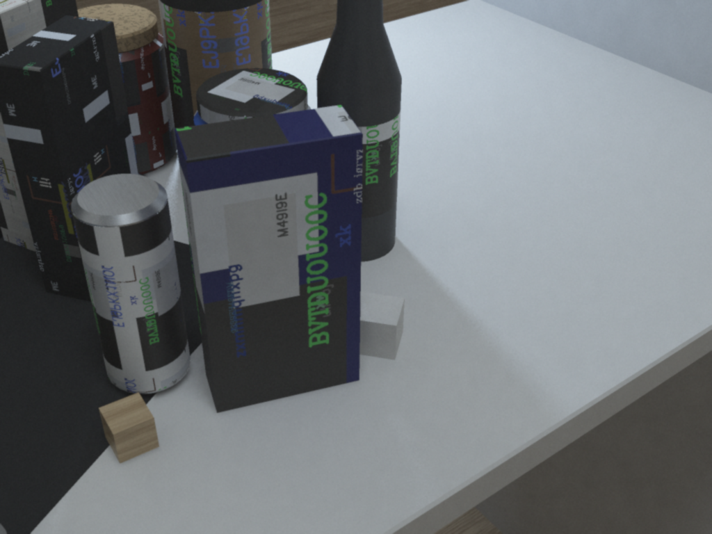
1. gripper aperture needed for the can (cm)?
5.2 cm
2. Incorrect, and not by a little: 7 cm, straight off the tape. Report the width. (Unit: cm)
7 cm
